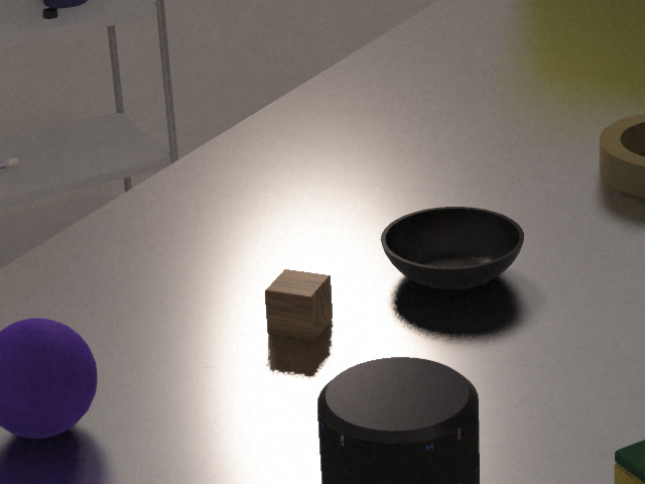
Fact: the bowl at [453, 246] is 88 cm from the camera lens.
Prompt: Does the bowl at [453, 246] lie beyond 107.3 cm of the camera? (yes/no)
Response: no

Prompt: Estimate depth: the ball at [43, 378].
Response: 72.2 cm

